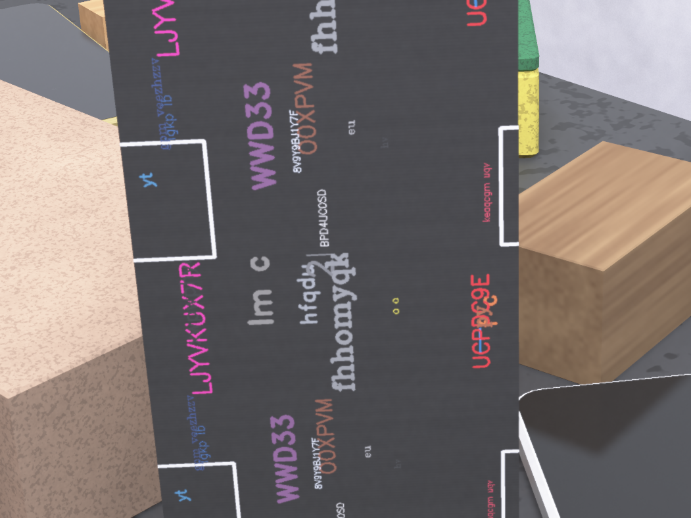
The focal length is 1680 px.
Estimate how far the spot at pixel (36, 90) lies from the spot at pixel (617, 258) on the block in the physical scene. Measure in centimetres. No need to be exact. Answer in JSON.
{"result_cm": 30}
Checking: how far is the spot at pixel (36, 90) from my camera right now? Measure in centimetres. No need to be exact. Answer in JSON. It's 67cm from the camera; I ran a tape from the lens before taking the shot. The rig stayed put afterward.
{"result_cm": 67}
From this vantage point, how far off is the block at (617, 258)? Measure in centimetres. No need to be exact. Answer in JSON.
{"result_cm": 45}
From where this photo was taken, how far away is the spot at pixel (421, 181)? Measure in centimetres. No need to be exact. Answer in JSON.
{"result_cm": 28}
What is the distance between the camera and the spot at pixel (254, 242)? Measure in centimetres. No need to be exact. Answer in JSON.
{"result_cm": 29}
